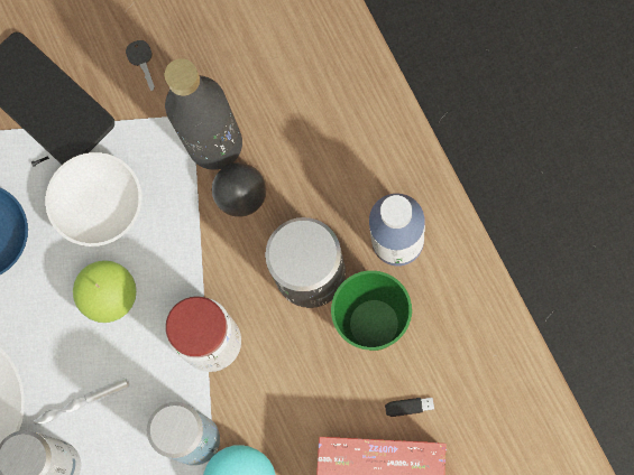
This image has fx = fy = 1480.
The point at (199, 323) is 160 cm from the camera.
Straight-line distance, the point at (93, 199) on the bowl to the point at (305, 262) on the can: 30 cm.
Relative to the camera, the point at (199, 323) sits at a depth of 160 cm.
